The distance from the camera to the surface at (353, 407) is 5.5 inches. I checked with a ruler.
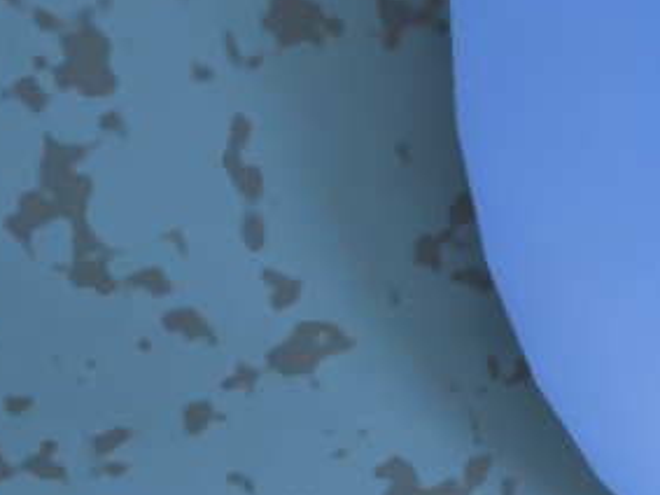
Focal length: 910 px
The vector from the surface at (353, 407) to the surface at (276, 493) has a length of 0.7 inches.
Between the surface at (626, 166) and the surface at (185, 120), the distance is 2.5 inches.
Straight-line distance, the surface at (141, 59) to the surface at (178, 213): 0.8 inches.
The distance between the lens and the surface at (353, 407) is 5.5 inches.
